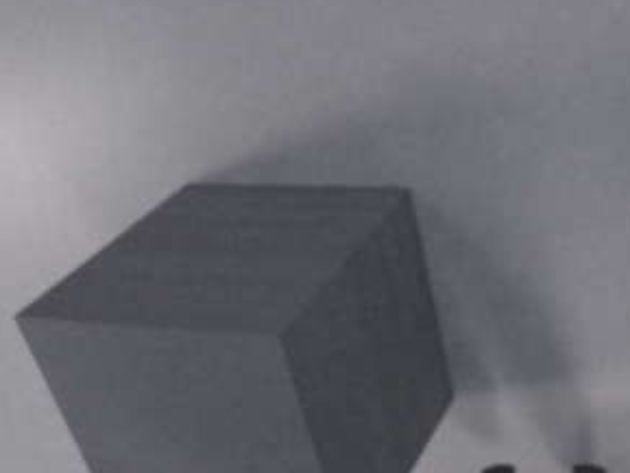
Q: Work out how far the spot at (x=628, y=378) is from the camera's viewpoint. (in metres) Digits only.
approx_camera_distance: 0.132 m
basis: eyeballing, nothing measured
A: 0.109
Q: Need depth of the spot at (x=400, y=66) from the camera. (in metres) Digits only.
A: 0.104
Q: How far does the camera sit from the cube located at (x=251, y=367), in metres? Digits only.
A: 0.092
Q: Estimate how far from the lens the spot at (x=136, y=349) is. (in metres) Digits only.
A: 0.098
